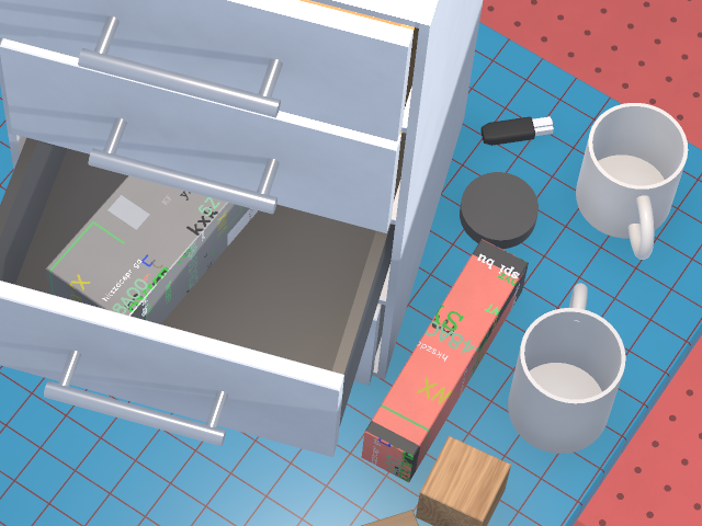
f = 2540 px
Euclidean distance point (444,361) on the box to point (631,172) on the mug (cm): 24
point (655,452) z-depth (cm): 279
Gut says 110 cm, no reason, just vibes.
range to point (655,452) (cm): 279
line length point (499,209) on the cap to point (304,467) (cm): 25
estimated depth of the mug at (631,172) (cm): 195
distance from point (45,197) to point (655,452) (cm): 119
